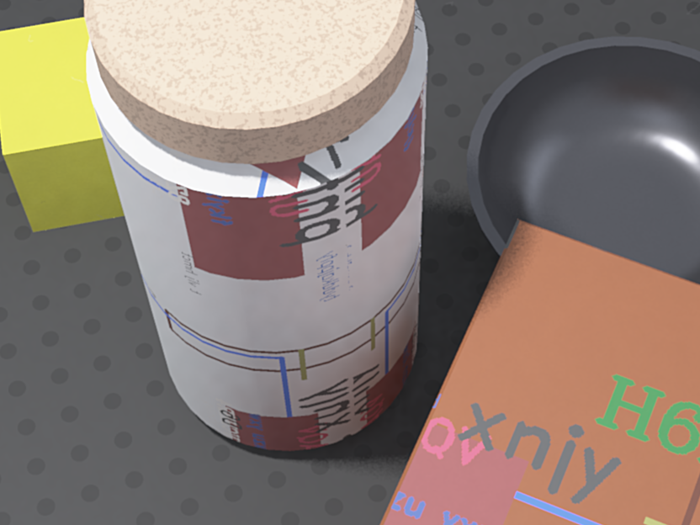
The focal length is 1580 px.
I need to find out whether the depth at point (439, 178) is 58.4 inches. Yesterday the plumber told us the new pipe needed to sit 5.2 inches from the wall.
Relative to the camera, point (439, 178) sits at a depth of 17.1 inches.
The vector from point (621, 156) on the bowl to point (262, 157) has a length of 7 inches.
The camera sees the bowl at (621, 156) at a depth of 17 inches.
